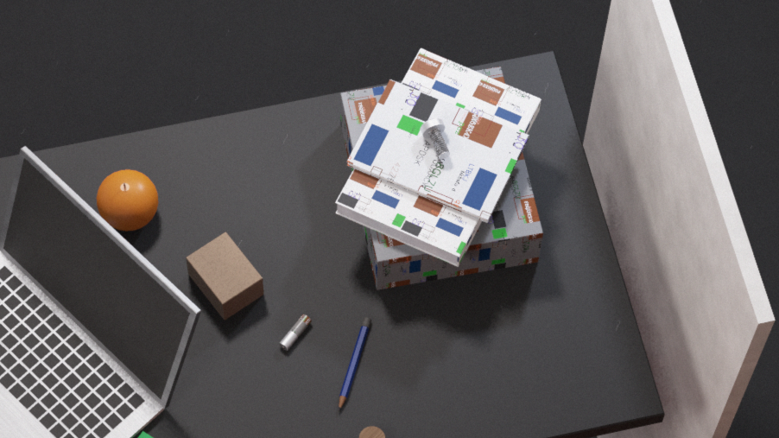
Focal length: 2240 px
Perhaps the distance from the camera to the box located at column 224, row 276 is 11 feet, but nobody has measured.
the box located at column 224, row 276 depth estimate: 9 feet
